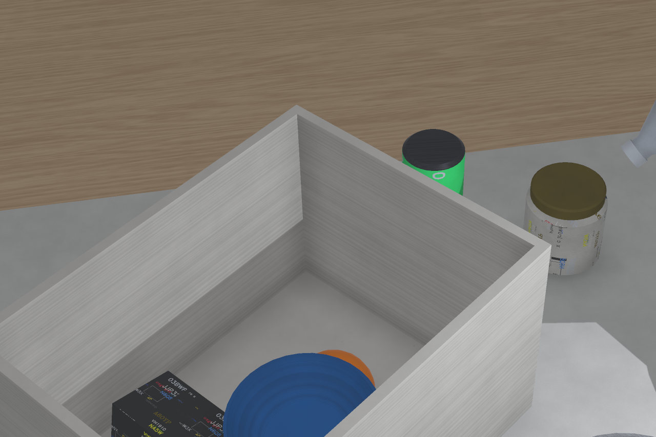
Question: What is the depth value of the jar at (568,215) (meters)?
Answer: around 1.35m

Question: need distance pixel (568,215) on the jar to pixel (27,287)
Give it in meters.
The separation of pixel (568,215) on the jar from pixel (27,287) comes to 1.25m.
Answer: 1.25m

